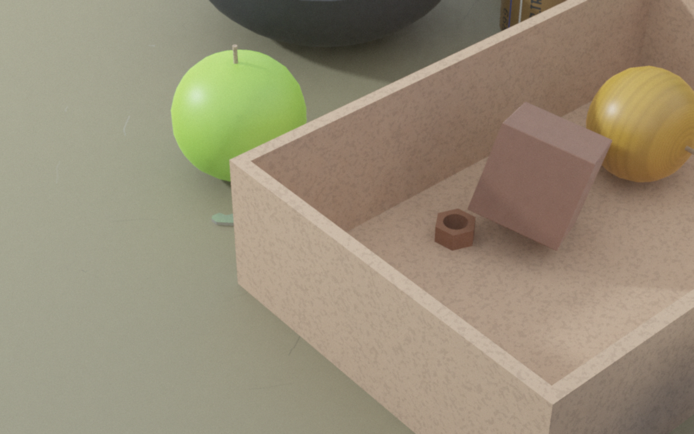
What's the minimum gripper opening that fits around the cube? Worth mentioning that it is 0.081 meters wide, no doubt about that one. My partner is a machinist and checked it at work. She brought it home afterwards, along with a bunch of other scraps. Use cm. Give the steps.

Real span = 8.1 cm (given)
So the width is 8.1 cm.
